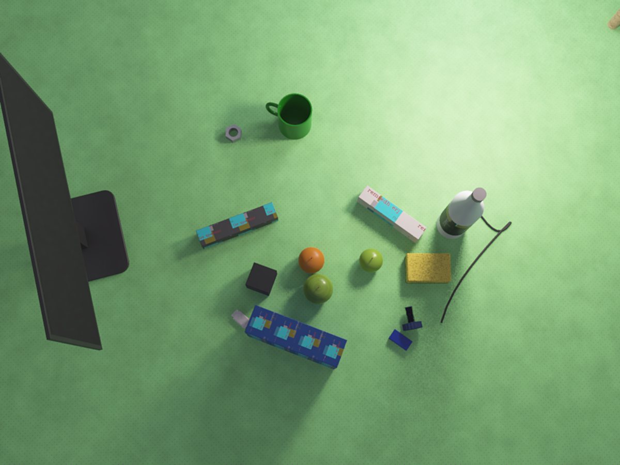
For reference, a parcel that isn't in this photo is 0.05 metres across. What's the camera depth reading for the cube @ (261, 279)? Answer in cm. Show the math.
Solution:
Physical span ≈ 6.3 cm
Edges: (249, 274), (273, 283)
Apparent span = sqrt((273 - 249)^2 + (283 - 274)^2) = 26 px
Focal length ≈ 740 px
Depth = focal length * physical span / apparent span = 740 * 6.3 / 26 = 179.3 cm
